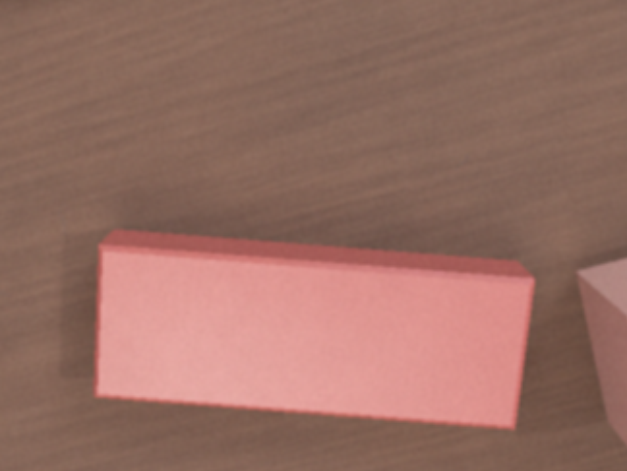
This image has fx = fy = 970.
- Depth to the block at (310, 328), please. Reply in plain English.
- Approximately 22.2 centimetres.
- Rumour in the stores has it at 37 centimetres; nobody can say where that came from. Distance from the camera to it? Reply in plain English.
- I'd say 22.2 centimetres.
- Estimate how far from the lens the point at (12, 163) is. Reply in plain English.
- I'd estimate 23.5 centimetres.
